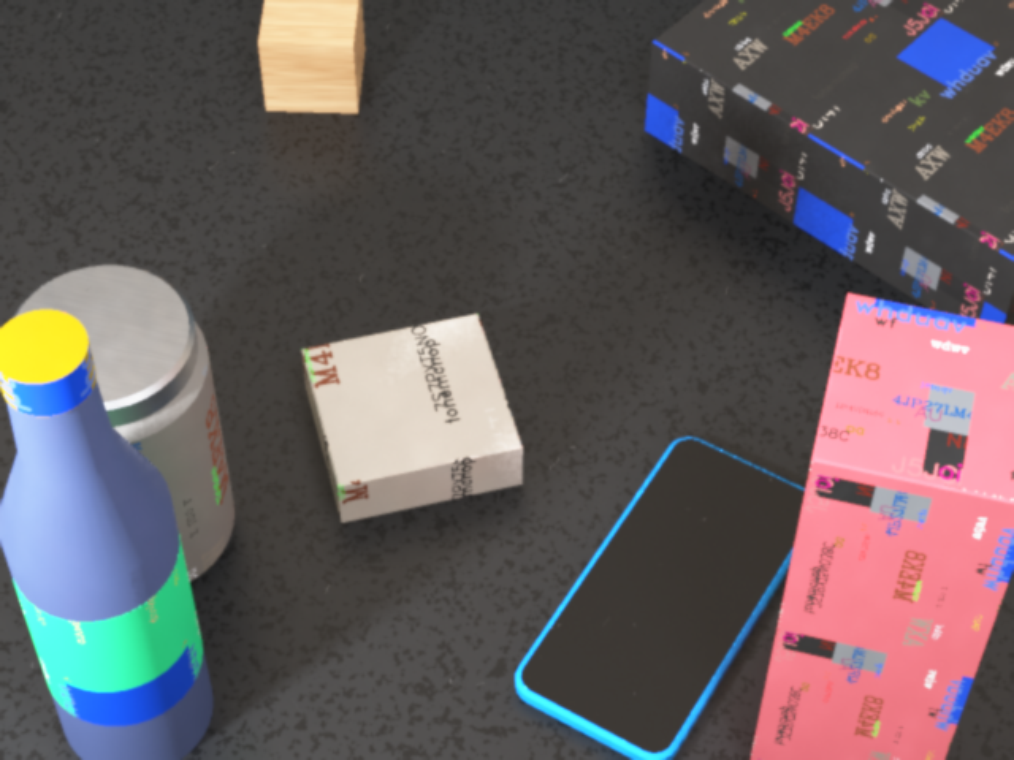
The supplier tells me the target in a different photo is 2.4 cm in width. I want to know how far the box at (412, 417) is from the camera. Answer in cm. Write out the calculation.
True span ≈ 8.1 cm
Endpoints: (318, 436), (504, 396)
Span in pixels = √((504 − 318)² + (436 − 396)²) = 190 px
Focal length ≈ 2120 px
Distance = focal length × true span / span in pixels = 2120 × 8.1 / 190 = 90.4 cm
